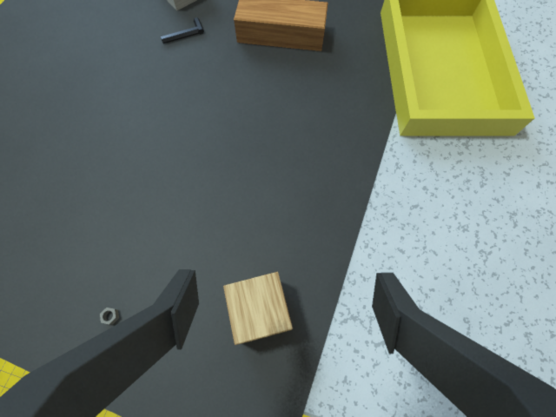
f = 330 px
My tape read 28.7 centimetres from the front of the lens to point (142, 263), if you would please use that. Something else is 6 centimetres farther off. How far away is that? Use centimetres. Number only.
34.7
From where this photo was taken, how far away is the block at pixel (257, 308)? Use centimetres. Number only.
23.3
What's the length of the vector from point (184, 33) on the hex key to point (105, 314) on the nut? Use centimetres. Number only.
31.4
